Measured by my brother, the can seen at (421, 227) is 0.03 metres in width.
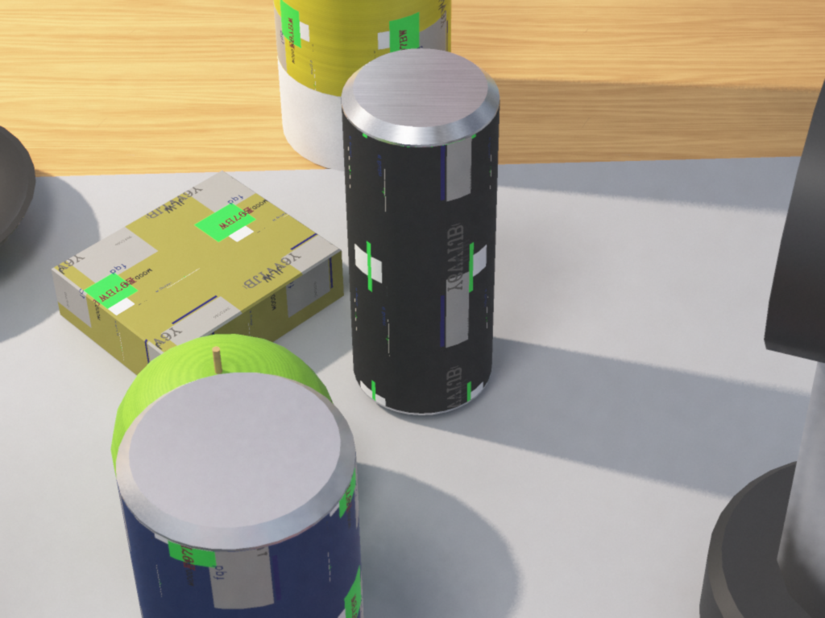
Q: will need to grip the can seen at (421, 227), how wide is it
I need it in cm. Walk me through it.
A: True size = 3.0 cm (as stated)
No estimate is needed, so the answer is 3.0 cm.
